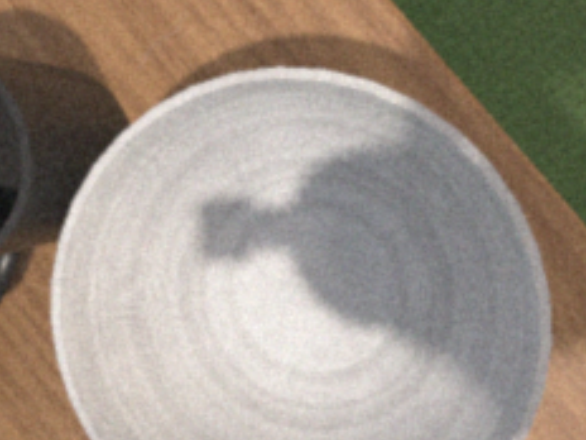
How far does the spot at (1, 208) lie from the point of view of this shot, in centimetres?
approximately 30cm

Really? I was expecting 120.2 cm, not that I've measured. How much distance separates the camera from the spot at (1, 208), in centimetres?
approximately 30cm

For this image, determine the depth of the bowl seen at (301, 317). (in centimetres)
approximately 28.2cm

